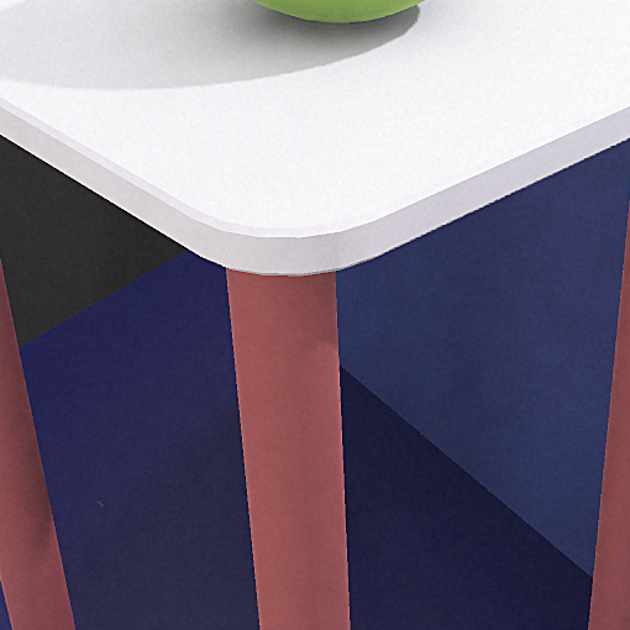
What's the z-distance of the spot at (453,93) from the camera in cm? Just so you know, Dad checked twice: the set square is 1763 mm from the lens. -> 23.6 cm
